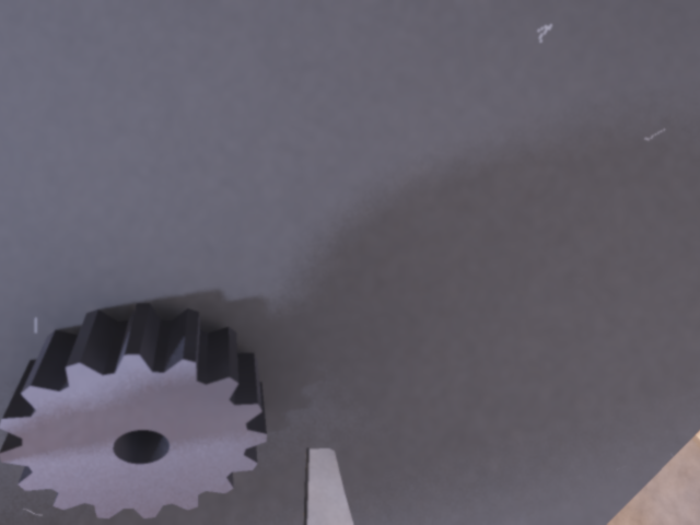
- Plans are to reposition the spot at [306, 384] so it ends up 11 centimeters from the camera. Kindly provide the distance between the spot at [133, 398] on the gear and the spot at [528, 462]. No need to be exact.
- Estimated: 16 centimeters.
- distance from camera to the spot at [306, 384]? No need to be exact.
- It's roughly 14 centimeters from the lens.
